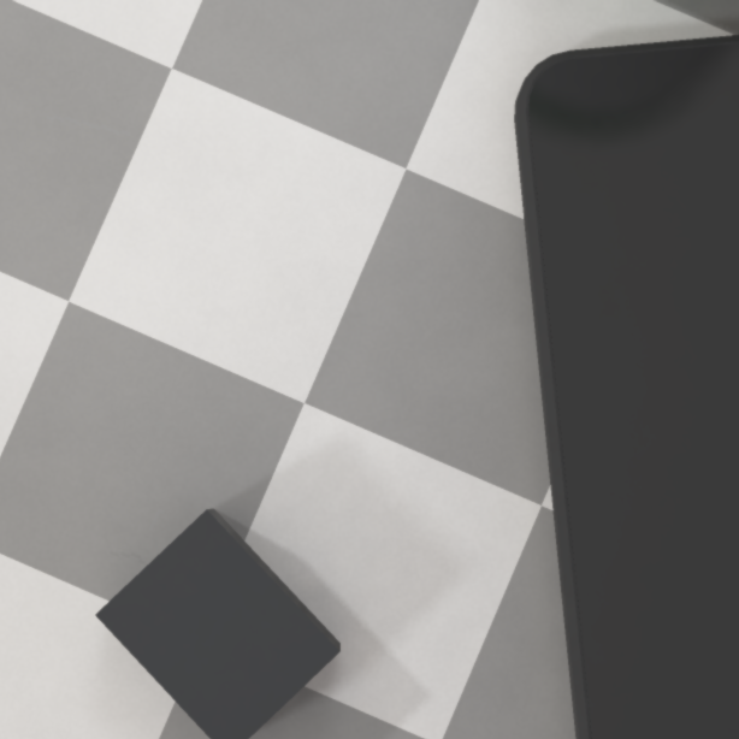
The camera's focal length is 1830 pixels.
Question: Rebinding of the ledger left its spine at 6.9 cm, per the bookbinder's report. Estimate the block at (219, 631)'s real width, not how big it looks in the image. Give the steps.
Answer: Distance from the camera ≈ 30.5 cm
Opposite edges: (153, 561), (285, 702)
Span in the image = √((285 - 153)² + (702 - 561)²) = 193 px
Real span = distance from the camera · span in the image / focal length = 30.5 · 193 / 1830 = 3.2 cm
